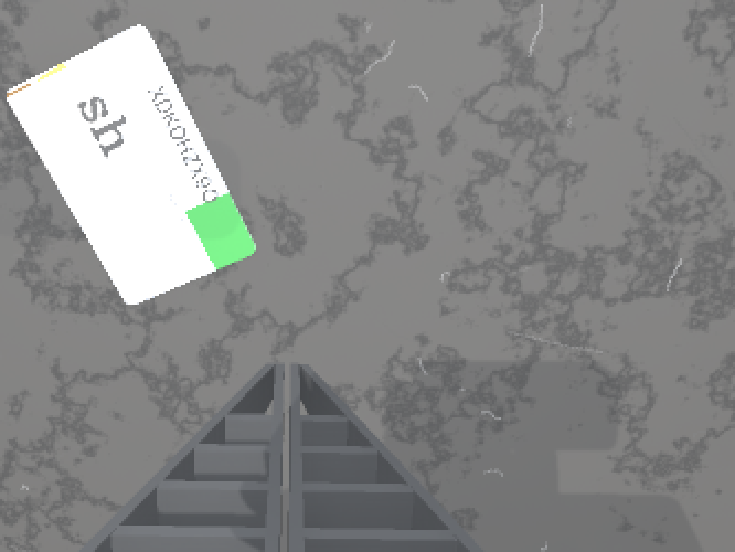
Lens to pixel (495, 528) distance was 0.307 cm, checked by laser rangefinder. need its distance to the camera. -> About 0.307 m, going by the photo. Is 0.307 cm a typo?
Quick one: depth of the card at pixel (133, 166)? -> 0.24 m
